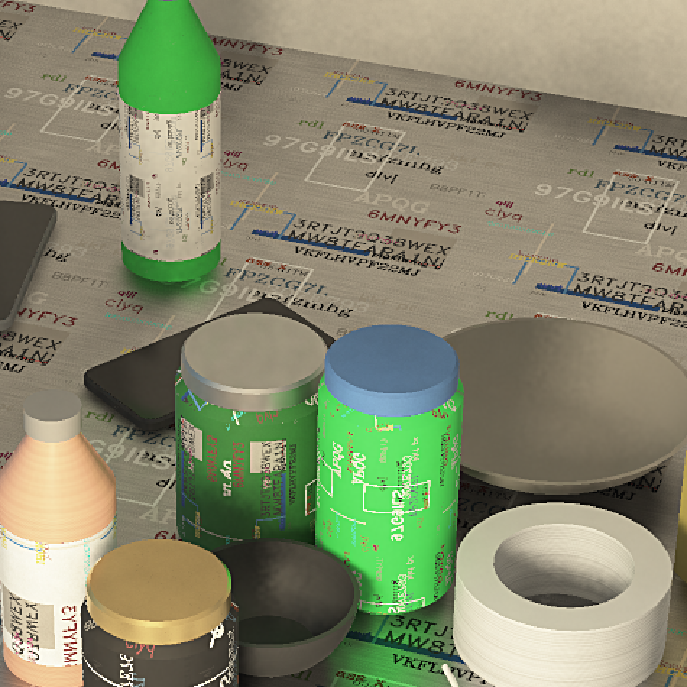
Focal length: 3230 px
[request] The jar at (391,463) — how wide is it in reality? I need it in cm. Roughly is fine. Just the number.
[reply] 8
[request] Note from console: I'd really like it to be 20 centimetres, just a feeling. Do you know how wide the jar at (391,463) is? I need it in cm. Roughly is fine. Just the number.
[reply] 8
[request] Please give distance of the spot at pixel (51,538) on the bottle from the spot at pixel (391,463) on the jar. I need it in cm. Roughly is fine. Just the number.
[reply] 19
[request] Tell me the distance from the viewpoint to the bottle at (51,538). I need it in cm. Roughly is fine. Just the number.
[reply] 167
